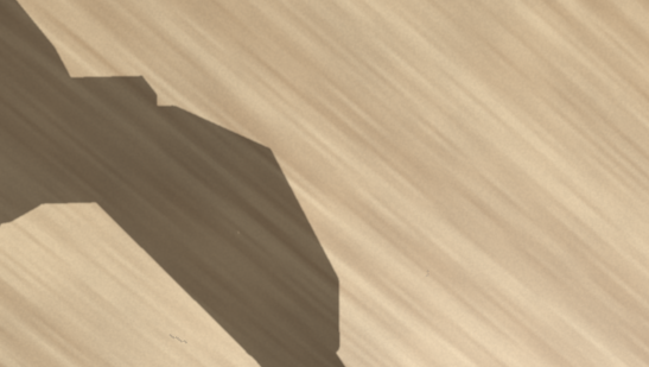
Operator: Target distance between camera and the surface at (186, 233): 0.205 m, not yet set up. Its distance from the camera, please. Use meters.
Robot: 0.16
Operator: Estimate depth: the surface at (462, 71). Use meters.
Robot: 0.168
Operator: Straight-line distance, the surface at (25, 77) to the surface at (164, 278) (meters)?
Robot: 0.061
